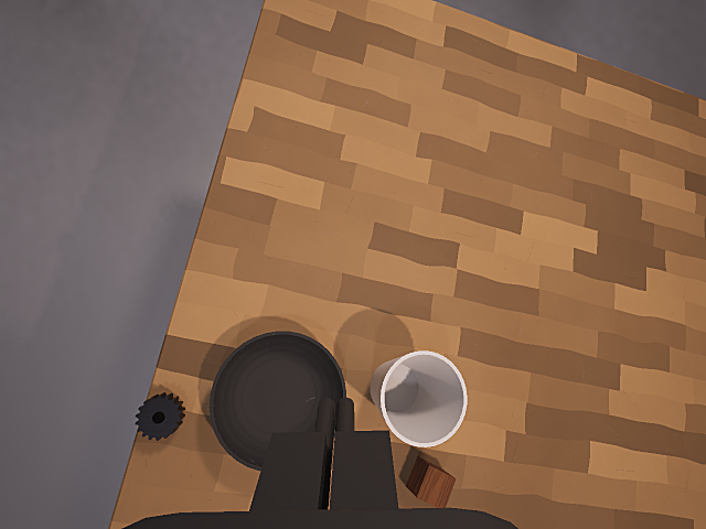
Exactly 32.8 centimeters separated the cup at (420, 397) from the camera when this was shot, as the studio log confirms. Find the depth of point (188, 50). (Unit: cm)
107.8 centimeters
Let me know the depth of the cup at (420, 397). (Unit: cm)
32.8 centimeters
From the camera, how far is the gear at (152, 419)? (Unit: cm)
27.9 centimeters
